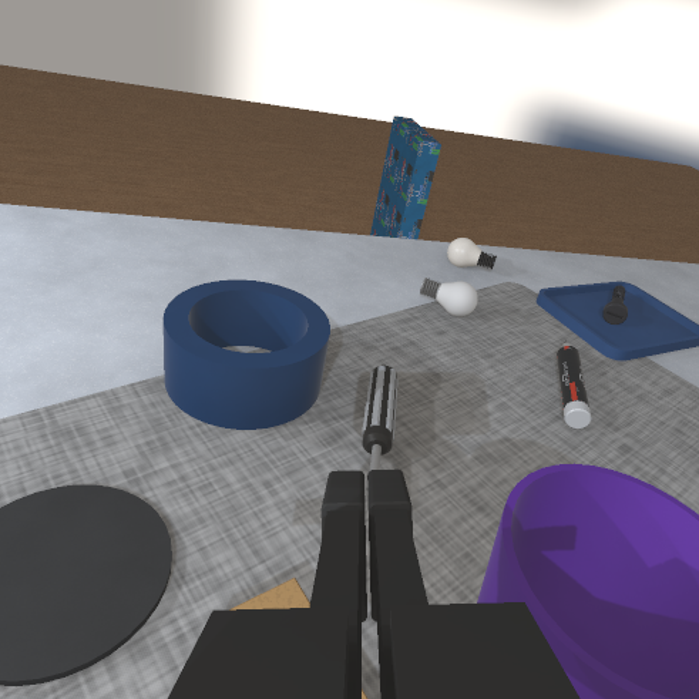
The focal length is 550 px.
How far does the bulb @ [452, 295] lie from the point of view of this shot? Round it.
Close to 49 centimeters.
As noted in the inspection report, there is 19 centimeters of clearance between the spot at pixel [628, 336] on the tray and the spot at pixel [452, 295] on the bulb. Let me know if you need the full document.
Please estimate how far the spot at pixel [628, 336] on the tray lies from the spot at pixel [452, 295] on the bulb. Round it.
You said it's 19 centimeters.
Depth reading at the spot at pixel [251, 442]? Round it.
The camera is 34 centimeters from the spot at pixel [251, 442].
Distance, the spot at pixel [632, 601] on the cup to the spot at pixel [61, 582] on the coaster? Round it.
Straight line: 24 centimeters.
